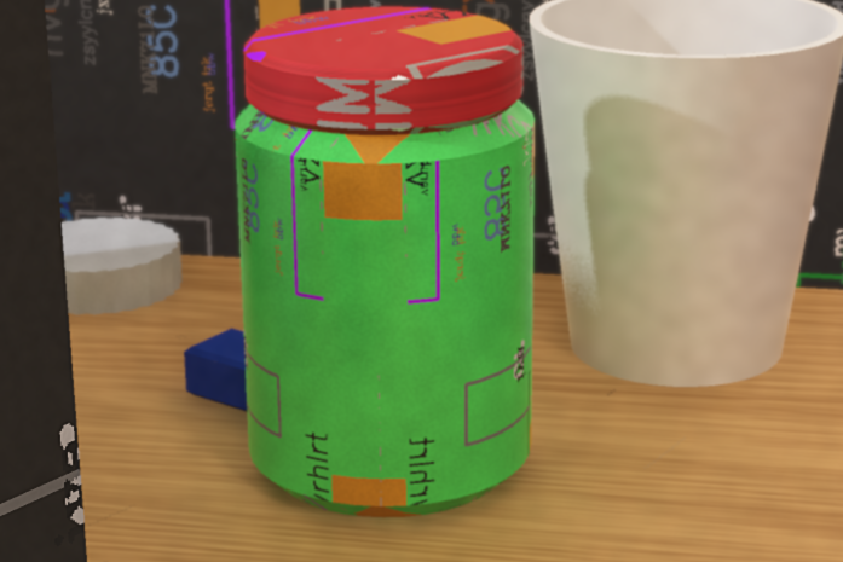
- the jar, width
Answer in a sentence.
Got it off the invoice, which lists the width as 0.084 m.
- The answer is 0.084 m.
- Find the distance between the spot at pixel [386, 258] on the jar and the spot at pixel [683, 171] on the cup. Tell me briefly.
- Straight line: 0.129 m.
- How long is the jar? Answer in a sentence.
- It's 0.15 m long.
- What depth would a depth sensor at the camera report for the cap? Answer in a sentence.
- It's 0.744 m away.
